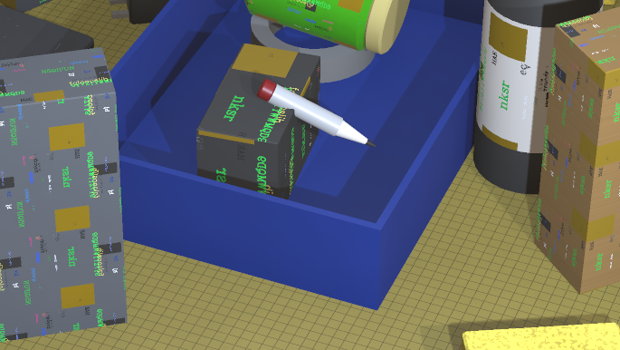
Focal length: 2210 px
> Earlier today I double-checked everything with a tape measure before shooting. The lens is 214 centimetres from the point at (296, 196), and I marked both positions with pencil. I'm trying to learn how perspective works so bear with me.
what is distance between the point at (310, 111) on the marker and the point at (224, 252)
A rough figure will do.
about 16 centimetres
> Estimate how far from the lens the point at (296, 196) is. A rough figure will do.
214 centimetres
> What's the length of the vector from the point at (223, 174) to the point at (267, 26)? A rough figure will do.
about 28 centimetres
